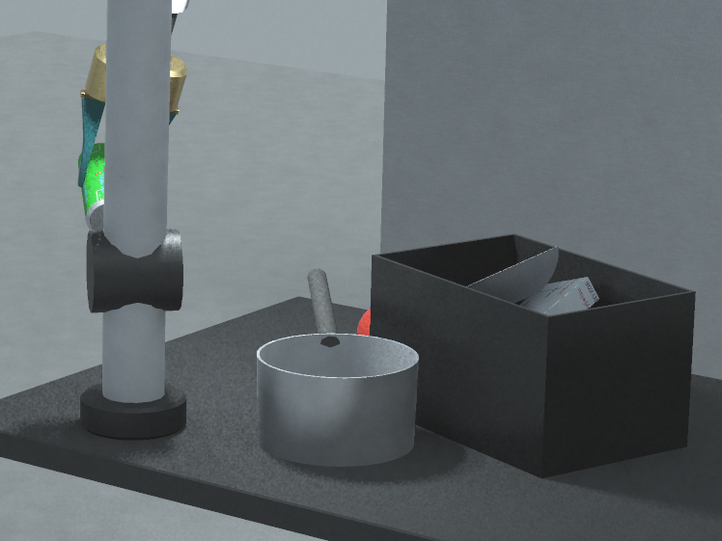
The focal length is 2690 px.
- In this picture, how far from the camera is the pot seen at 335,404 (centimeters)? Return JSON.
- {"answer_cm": 274}
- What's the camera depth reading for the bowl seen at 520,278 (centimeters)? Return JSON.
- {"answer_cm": 283}
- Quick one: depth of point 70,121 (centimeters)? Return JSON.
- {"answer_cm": 766}
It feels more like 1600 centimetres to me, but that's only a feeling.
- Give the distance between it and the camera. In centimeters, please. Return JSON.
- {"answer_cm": 766}
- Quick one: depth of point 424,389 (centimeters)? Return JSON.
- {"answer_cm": 288}
